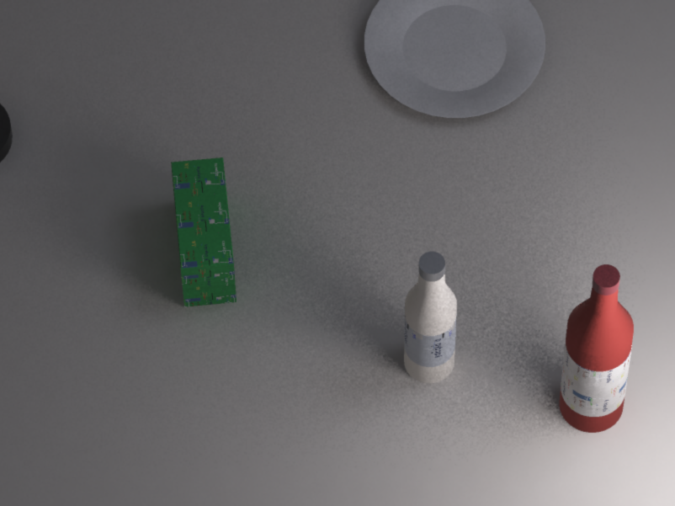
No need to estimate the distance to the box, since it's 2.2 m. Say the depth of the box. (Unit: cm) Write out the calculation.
Distance ≈ 220.0 cm, as given
Answer: 220.0 cm
